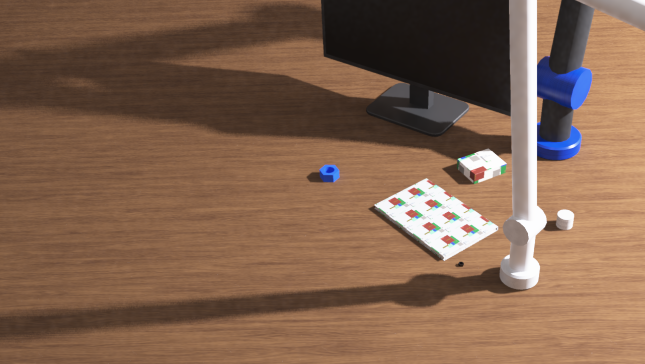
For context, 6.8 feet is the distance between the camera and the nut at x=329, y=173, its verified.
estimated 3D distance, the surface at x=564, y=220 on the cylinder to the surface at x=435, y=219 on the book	0.9 feet
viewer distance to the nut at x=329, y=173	6.8 feet
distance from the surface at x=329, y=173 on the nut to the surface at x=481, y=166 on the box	1.1 feet
